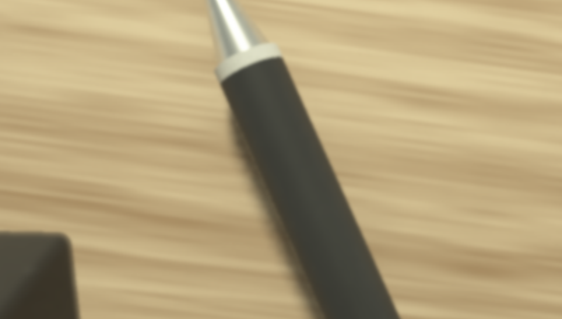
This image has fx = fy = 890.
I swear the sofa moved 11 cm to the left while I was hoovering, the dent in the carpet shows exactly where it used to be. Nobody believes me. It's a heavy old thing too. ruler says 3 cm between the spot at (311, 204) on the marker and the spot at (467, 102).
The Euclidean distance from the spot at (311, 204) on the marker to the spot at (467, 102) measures 3 cm.
